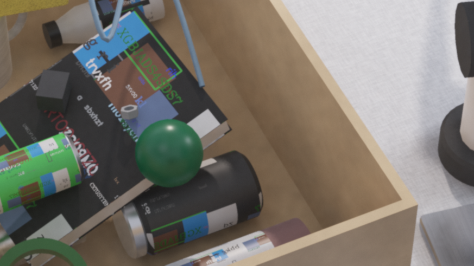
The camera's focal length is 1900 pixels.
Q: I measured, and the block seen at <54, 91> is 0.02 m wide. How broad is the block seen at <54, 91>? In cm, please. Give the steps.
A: Actual size ~ 2.0 cm, as given
There's nothing to calculate: the width is 2.0 cm.
